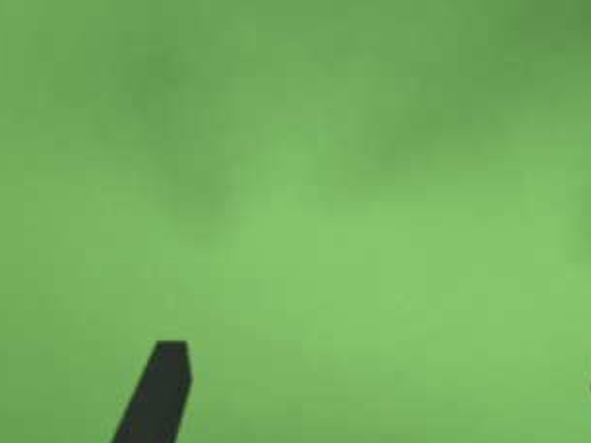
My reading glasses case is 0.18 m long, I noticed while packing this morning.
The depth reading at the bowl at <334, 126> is 0.11 m.
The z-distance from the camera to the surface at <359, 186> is 0.12 m.
